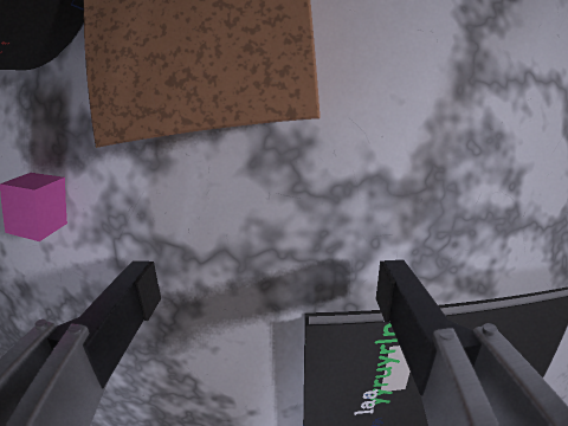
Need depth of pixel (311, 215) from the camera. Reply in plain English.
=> Roughly 146mm.
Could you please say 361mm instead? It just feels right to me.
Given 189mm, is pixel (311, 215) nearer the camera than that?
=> yep
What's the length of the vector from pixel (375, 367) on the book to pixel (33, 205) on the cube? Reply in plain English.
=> It comes to 183mm.
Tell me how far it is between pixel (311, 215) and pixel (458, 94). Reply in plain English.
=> I'd say 85mm.
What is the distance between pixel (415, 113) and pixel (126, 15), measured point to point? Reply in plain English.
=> It's about 117mm.
